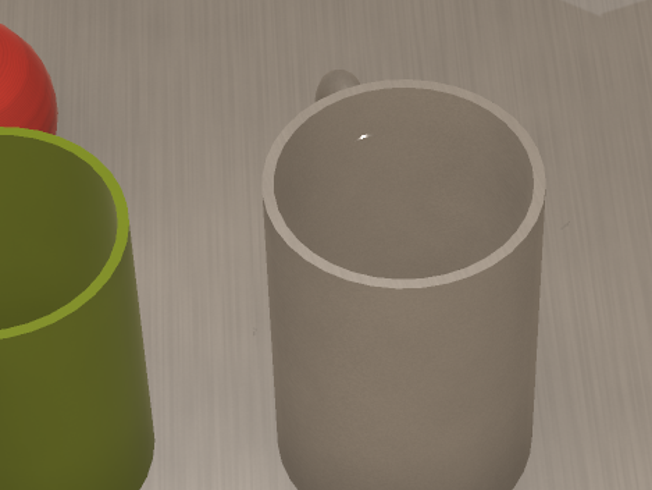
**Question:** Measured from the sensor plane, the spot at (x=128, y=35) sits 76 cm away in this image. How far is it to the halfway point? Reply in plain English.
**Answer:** That would be 38 cm.

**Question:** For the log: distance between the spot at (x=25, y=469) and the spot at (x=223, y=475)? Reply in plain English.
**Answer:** Straight line: 5.9 cm.

